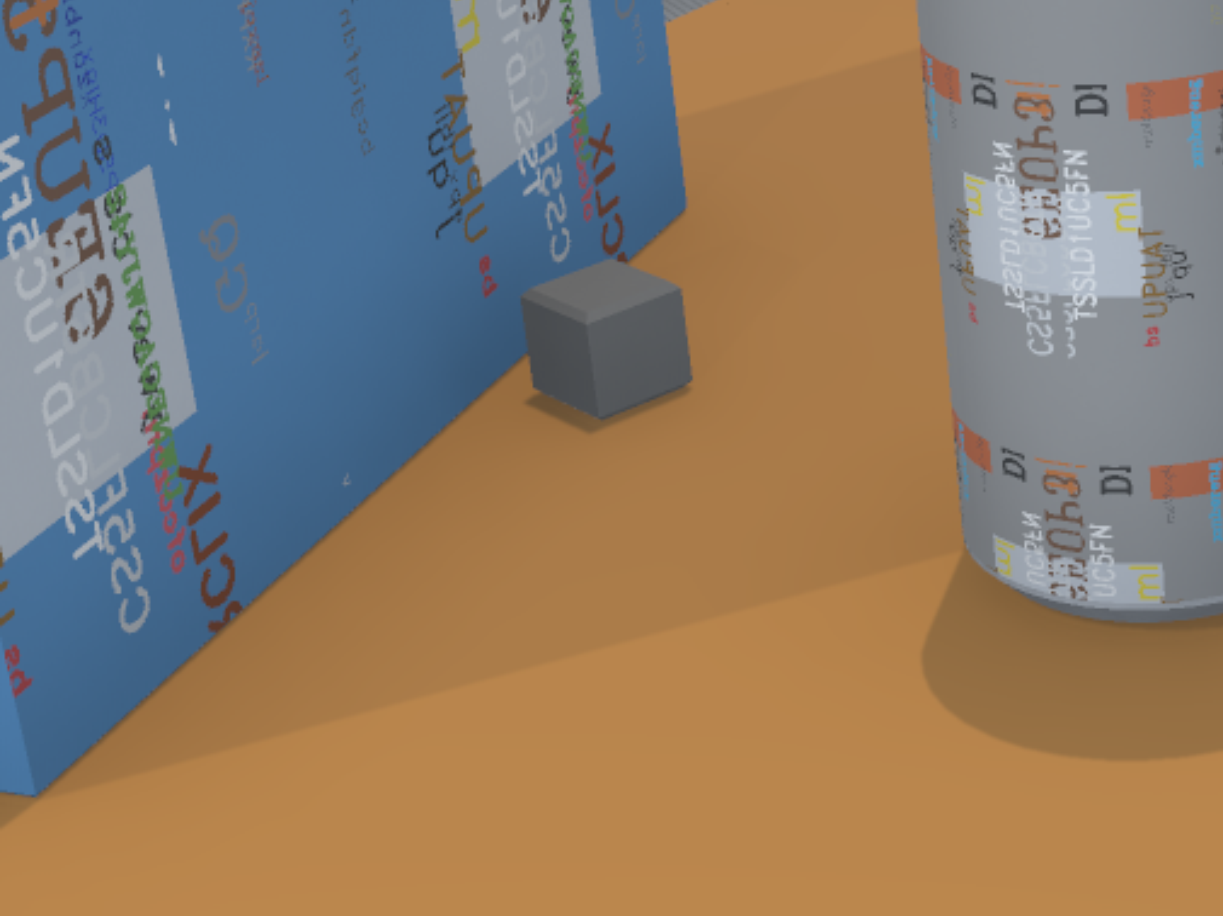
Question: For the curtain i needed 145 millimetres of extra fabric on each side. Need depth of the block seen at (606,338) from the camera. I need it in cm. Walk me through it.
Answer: Physical size: about 2.5 cm
Edge pixels: (530, 351), (683, 329)
Size in the image = sqrt((683 - 530)^2 + (351 - 329)^2) = 155 px
Focal length: about 3130 px
Depth = focal length * physical size / size in the image = 3130 * 2.5 / 155 = 50.5 cm
